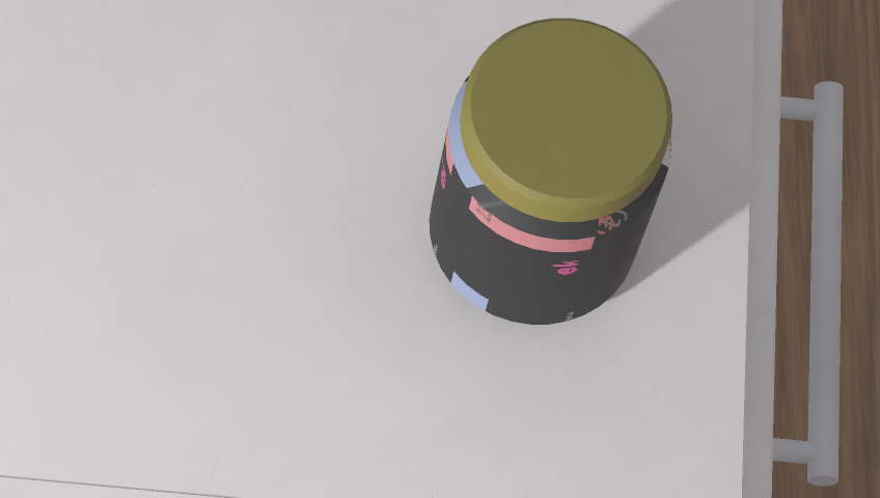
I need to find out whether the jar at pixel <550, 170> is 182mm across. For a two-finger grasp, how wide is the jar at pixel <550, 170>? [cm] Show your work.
Depth ~ 90.1 cm
Edges: (445, 136), (654, 205)
Span in the image = sqrt((654 - 445)**2 + (205 - 136)**2) = 220 px
Focal length ~ 2940 px
Actual span = depth * span in the image / focal length = 90.1 * 220 / 2940 = 6.7 cm
